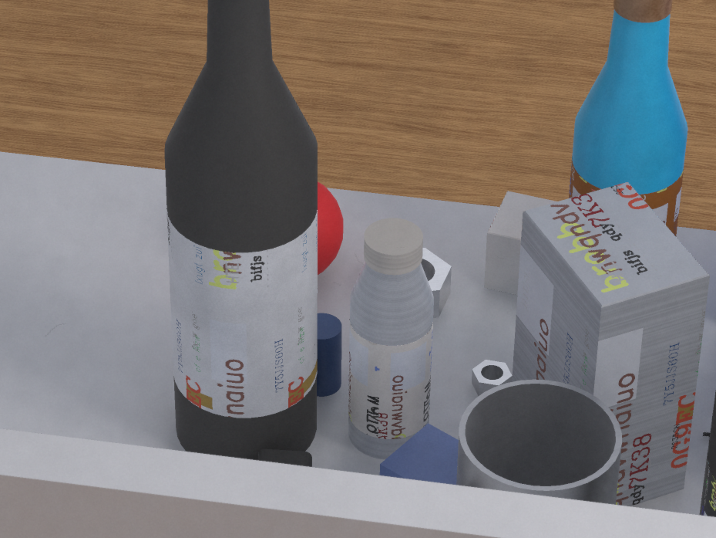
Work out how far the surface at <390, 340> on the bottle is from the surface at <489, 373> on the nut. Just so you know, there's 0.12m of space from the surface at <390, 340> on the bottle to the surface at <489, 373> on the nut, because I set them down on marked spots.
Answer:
0.12m
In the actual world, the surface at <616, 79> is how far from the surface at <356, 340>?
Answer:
0.2m
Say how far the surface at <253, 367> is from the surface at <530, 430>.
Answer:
0.15m
